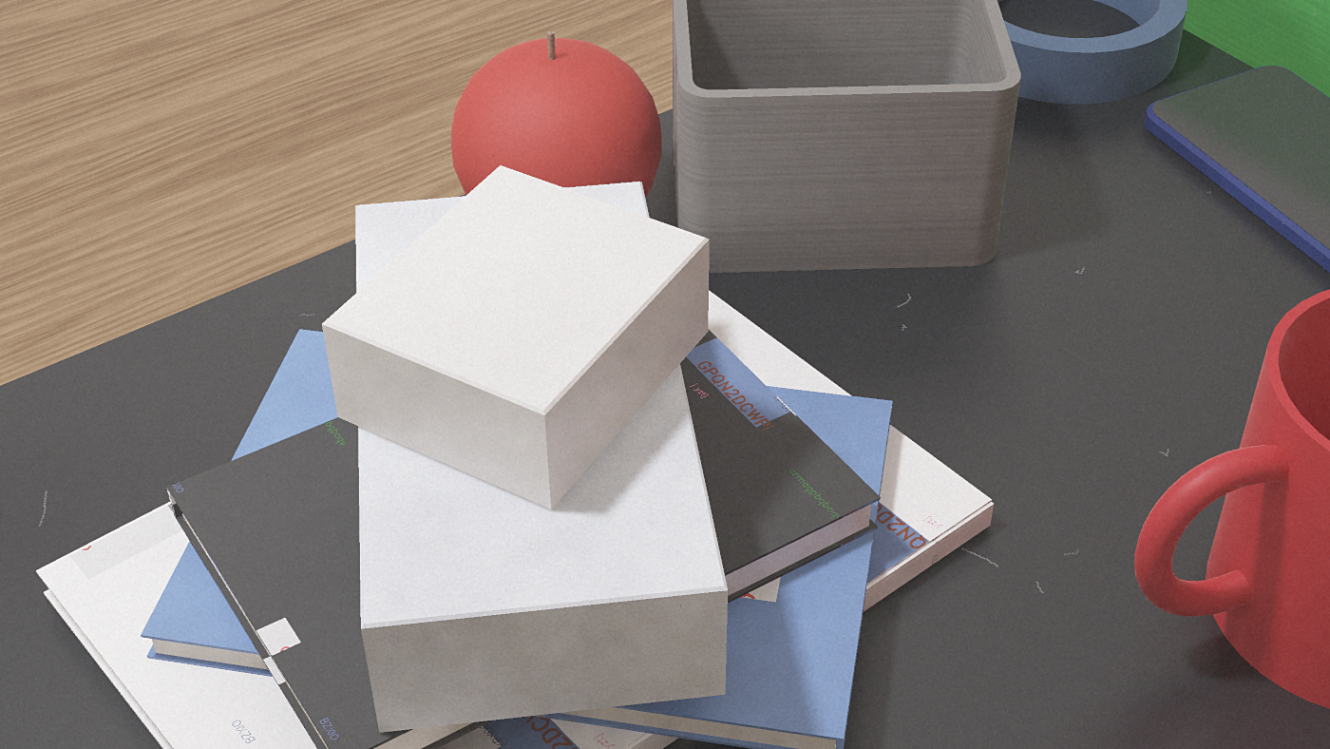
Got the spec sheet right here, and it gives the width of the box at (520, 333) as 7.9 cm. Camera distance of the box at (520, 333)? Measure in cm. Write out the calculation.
Actual size = 7.9 cm (from the question)
Edge pixels: (384, 268), (658, 386)
Size in pixels = sqrt((658 - 384)^2 + (386 - 268)^2) = 298 px
Focal length ≈ 1850 px
Distance = focal length * actual size / size in pixels = 1850 * 7.9 / 298 = 49.0 cm
